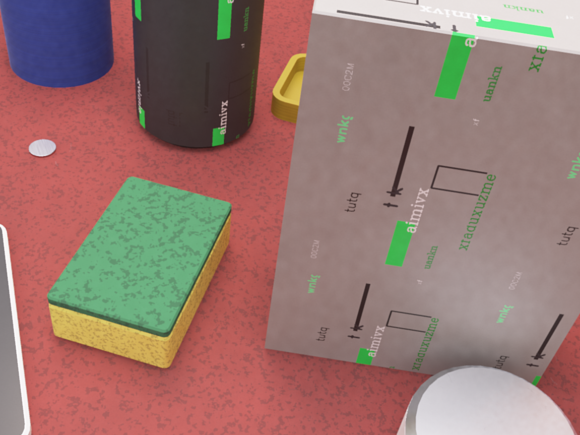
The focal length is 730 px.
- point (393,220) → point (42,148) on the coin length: 28.3 centimeters
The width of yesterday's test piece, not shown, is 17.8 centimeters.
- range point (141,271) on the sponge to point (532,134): 21.2 centimeters
